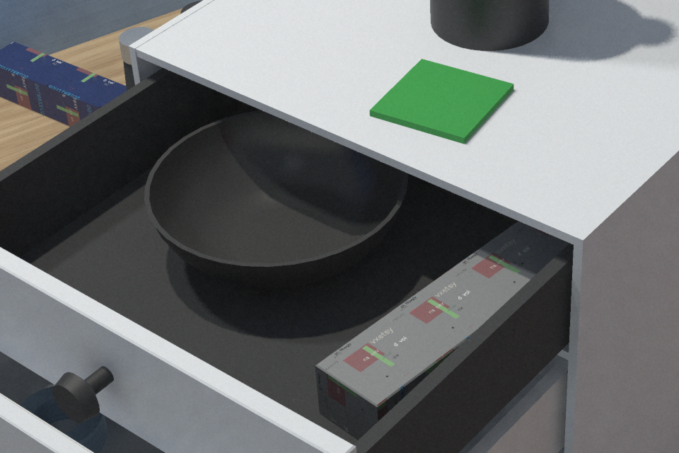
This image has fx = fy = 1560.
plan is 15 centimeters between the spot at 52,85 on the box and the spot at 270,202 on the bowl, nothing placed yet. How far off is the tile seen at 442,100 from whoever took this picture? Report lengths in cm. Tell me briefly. Estimated at 92.5 centimeters.
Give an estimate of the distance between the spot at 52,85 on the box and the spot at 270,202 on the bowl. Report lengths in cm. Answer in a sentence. I'd say 60.6 centimeters.
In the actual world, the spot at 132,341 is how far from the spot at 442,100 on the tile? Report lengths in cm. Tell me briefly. Close to 25.1 centimeters.
